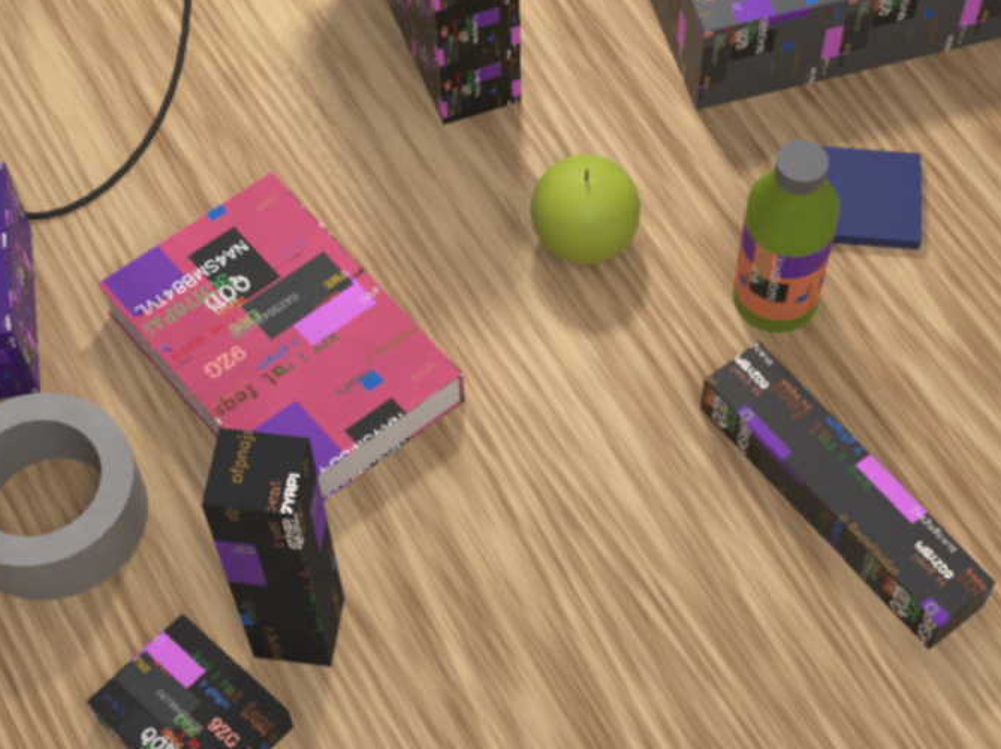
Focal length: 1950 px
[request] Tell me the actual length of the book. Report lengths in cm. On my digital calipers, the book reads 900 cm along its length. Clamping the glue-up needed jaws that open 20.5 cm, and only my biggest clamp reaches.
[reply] Roughly 19.8 cm. The 900 cm figure must have the wrong number or unit.
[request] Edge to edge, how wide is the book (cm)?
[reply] Approximately 13.7 cm.
